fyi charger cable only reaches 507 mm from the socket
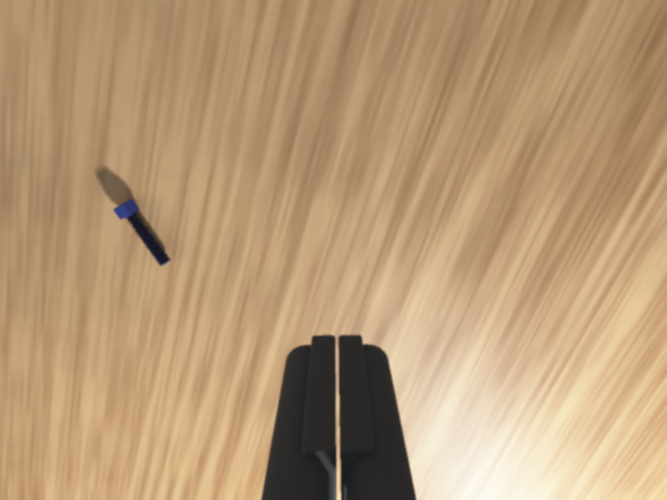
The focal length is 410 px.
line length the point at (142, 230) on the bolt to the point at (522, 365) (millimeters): 209
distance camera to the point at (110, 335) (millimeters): 215
